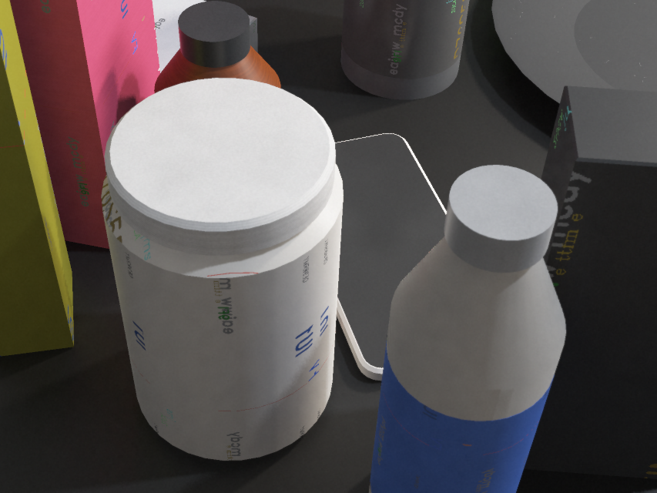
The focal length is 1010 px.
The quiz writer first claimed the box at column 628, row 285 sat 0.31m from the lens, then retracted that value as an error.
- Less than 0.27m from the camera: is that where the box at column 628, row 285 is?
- no
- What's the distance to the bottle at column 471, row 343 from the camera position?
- 0.29m from the camera.
